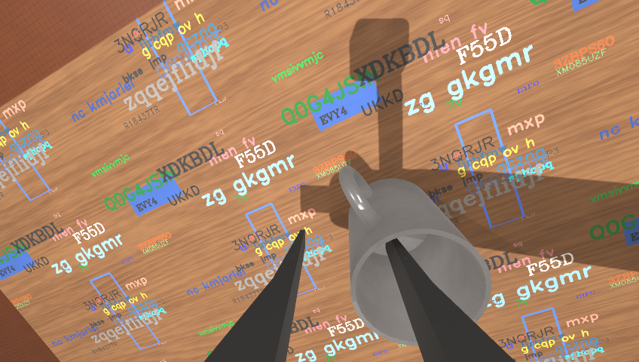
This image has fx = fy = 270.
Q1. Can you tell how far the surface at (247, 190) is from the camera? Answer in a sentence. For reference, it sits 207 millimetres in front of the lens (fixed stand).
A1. Measured from the camera, the surface at (247, 190) is 207 millimetres away.

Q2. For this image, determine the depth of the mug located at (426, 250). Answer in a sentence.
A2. The z-distance from the camera to the mug located at (426, 250) is 191 millimetres.

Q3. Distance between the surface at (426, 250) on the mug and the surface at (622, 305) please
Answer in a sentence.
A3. A straight line from the surface at (426, 250) on the mug to the surface at (622, 305) would be 159 millimetres long.

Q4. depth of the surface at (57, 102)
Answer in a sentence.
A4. Along the camera's viewing axis, the surface at (57, 102) is 202 millimetres out.

